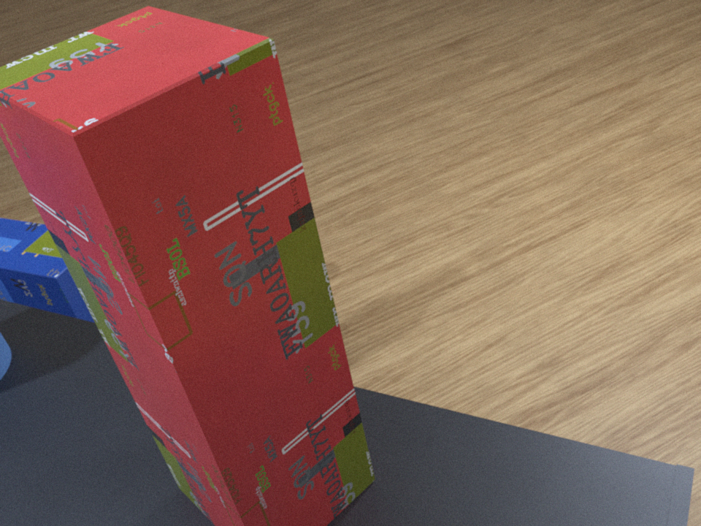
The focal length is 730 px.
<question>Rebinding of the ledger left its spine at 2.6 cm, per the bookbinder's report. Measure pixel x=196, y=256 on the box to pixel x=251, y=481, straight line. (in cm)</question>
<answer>10.7 cm</answer>
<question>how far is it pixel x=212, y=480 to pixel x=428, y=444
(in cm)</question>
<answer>11.9 cm</answer>
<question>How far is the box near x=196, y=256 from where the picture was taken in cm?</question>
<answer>22.9 cm</answer>
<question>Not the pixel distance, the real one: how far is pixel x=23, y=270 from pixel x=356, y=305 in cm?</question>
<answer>35.3 cm</answer>
